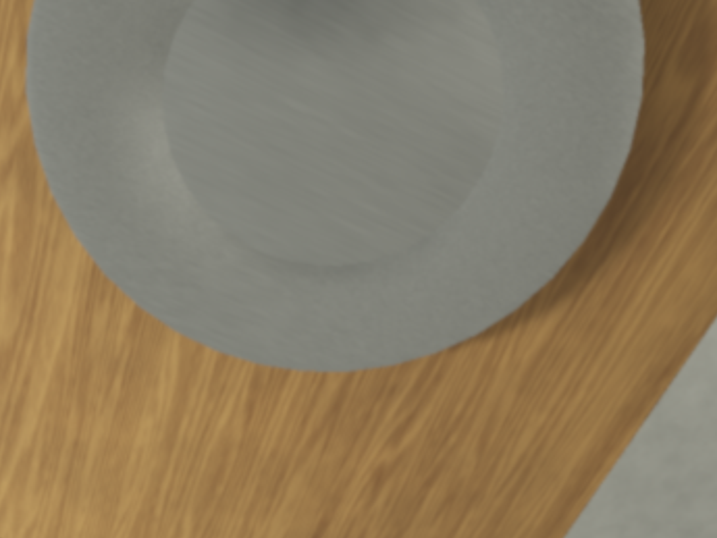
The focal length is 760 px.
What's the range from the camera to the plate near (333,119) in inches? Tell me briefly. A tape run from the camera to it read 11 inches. That's 11 inches.
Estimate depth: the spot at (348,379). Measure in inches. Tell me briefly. The camera is 13.3 inches from the spot at (348,379).
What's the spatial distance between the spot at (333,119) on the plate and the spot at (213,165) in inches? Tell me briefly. It comes to 1.9 inches.
